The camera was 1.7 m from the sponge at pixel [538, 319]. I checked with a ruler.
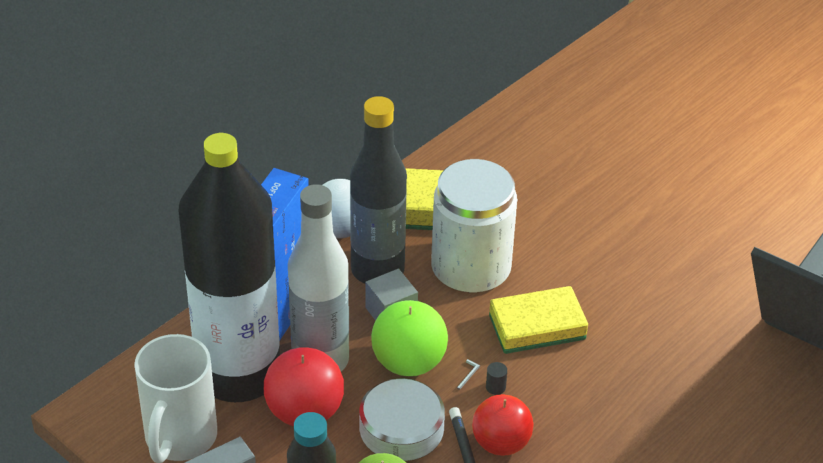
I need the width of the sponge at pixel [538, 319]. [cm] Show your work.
Depth = 170.0 cm (your figure)
Opposite edges: (533, 291), (543, 347)
Apparent span = √((543 − 533)² + (347 − 291)²) = 57 px
Focal length ≈ 1640 px
Real span = depth × apparent span ÷ focal length = 170.0 × 57 ÷ 1640 = 5.9 cm
